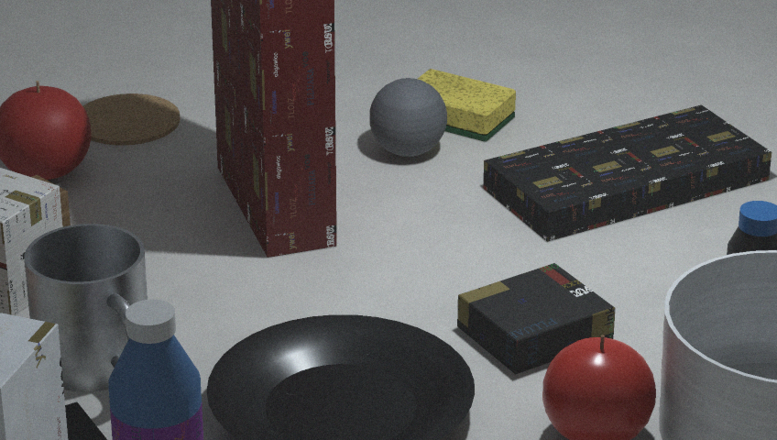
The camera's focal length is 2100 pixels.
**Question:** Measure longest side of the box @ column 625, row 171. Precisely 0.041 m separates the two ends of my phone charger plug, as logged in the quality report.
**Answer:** 0.23 m

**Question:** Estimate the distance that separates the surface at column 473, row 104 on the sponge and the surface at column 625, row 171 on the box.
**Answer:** 0.17 m

